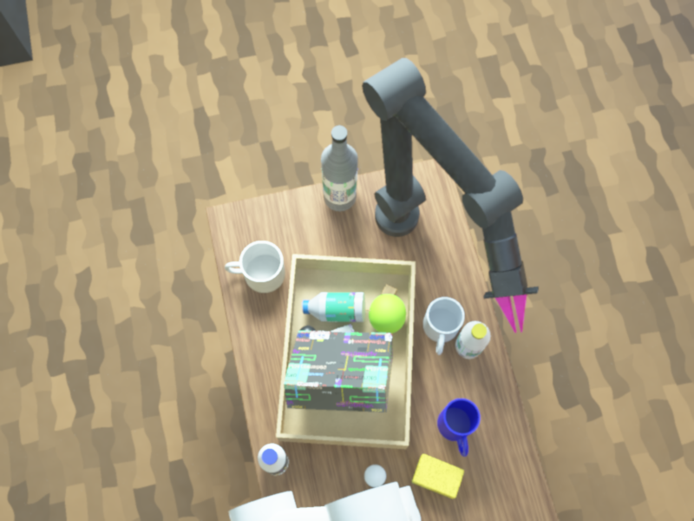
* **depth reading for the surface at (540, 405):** 2.27 metres
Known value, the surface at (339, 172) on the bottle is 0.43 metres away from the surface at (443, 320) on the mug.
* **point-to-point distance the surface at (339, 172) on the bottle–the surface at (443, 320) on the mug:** 0.43 metres
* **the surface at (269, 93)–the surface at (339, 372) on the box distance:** 1.52 metres
